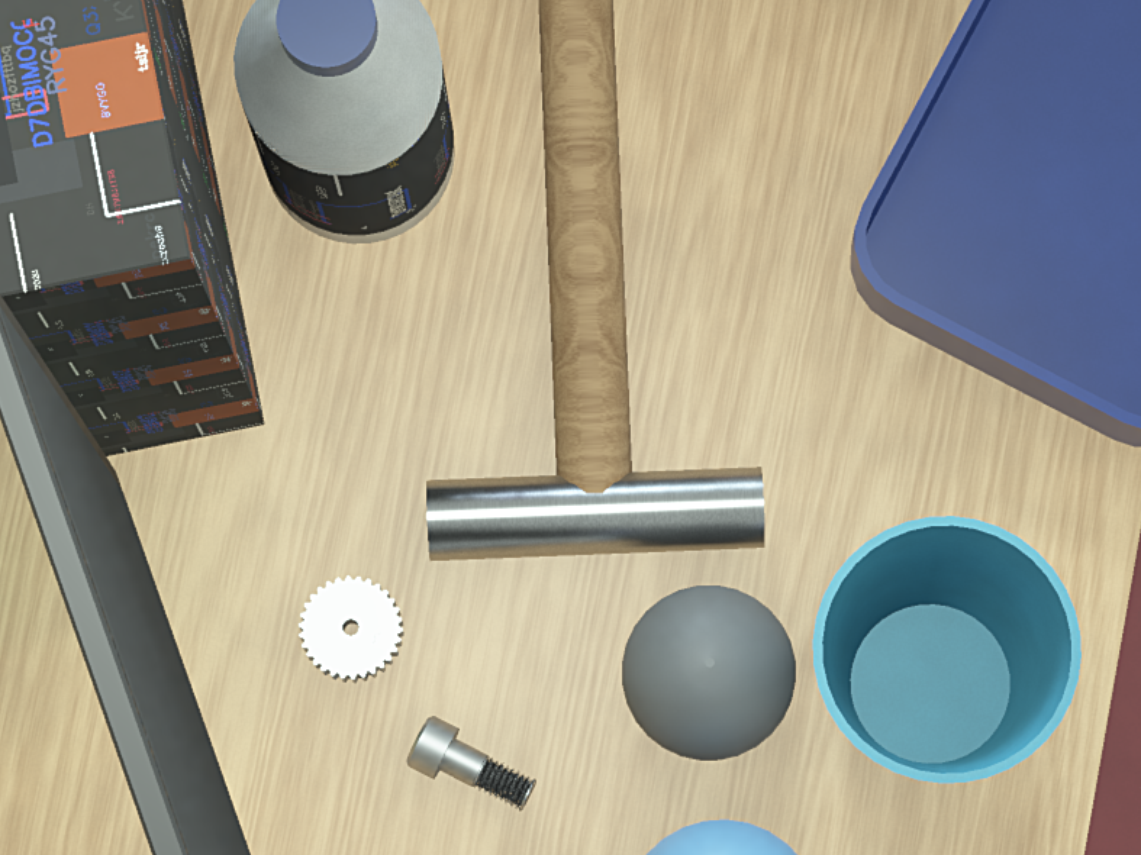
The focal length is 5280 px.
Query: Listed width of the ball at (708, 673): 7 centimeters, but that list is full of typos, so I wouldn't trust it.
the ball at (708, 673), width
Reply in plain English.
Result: Width-wise, the ball at (708, 673) comes in at 6 centimeters.
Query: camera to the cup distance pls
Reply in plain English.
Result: Relative to the camera, the cup sits at a depth of 174 centimeters.
